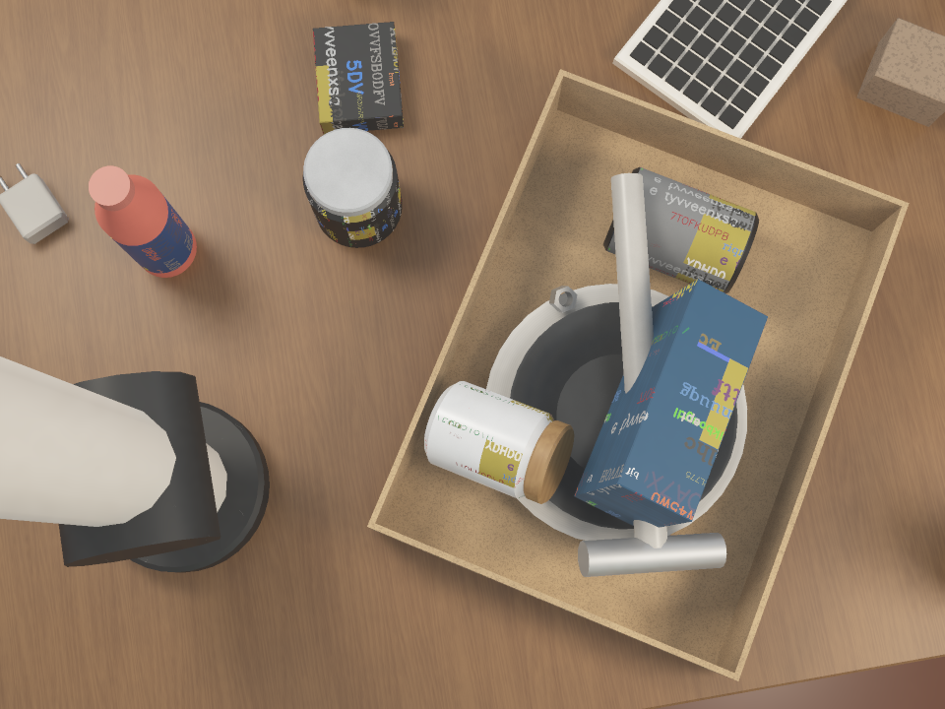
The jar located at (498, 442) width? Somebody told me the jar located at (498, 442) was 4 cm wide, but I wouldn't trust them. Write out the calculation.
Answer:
Distance ~ 91.4 cm
Edge pixels: (481, 484), (514, 401)
Size in pixels = sqrt((514 - 481)**2 + (484 - 401)**2) = 89 px
Focal length ~ 1200 px
Physical size = distance * size in pixels / focal length = 91.4 * 89 / 1200 = 6.8 cm
